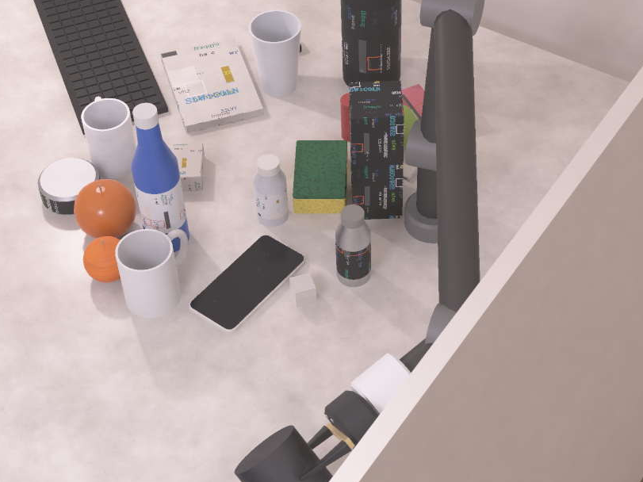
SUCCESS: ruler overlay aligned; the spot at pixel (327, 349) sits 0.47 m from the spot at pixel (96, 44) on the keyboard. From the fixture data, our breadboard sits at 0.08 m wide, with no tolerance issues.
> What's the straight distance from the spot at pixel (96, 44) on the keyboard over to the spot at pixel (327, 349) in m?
0.47 m
